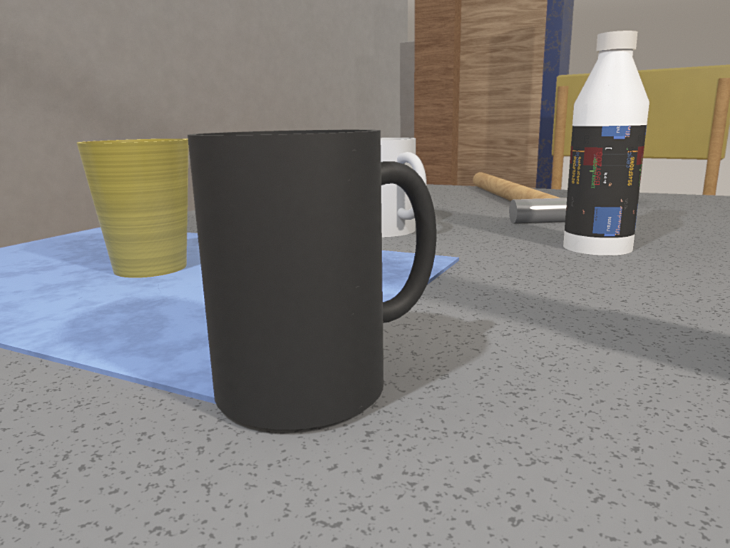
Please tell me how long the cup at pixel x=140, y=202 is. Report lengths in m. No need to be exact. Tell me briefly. 0.1 m or so.
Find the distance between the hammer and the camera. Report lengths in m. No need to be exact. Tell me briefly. Its depth is about 0.61 m.
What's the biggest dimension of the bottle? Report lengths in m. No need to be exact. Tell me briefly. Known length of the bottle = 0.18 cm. 0.18 cm can't be right. It looks like about 0.18 m.
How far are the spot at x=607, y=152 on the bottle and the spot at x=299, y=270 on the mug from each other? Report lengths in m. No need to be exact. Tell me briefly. Just about 0.35 m.
